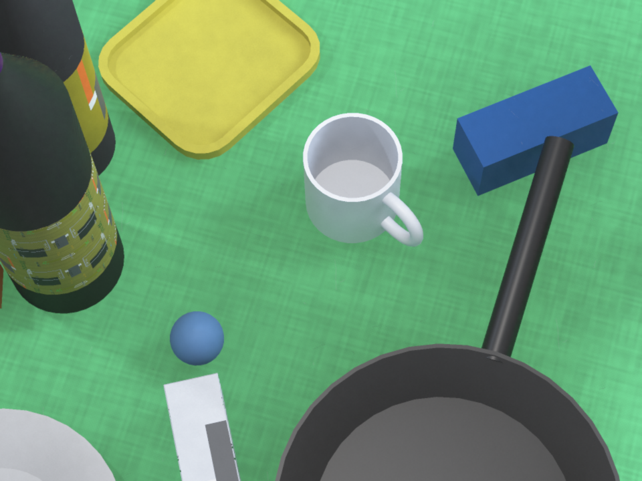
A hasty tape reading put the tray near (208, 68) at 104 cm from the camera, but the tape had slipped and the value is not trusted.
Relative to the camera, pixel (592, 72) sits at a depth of 111 cm.
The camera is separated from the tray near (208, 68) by 117 cm.
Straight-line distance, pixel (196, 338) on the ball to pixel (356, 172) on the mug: 19 cm.
